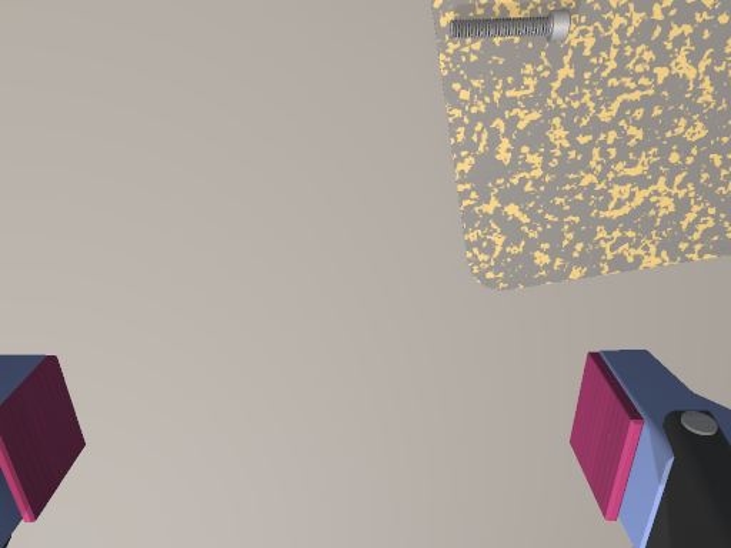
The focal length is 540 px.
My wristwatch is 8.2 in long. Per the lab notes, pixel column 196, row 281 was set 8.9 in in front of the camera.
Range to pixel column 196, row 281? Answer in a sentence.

The distance between the lens and pixel column 196, row 281 is 8.9 in.

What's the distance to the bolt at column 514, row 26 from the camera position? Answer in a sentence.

The distance from the camera to the bolt at column 514, row 26 is 6.6 in.

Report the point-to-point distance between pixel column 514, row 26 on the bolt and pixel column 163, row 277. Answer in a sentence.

The 3D distance between pixel column 514, row 26 on the bolt and pixel column 163, row 277 comes to 6.5 in.

